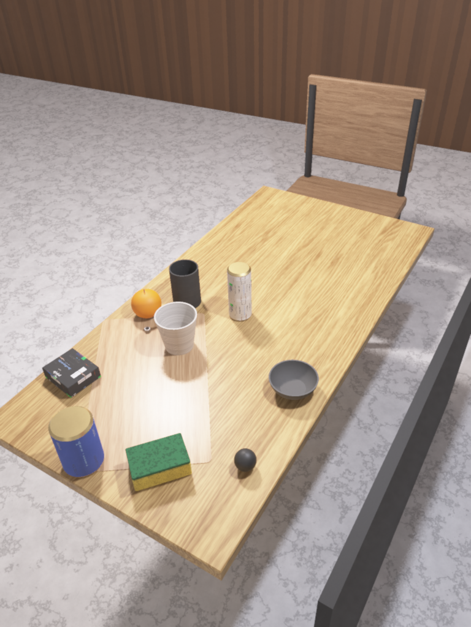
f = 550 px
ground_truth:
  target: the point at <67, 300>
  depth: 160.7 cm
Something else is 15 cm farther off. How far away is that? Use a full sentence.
Going by the figure you gave, it's 175.7 cm.
